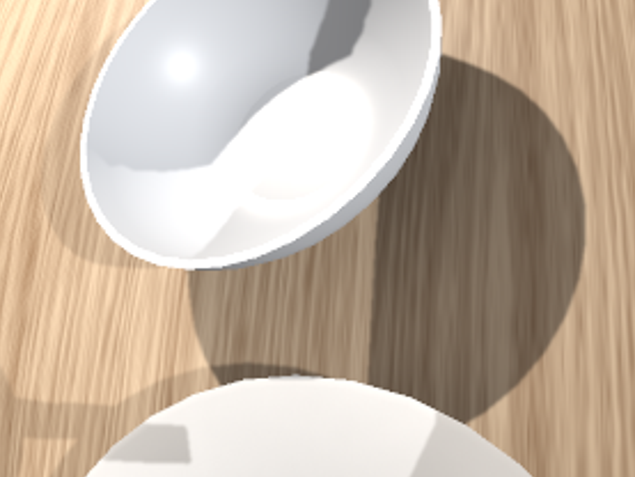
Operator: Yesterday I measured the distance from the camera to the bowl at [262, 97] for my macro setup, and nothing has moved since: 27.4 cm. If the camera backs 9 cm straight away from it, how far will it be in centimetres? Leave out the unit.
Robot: 36.4
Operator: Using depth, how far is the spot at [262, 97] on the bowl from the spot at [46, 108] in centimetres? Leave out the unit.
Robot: 12.6
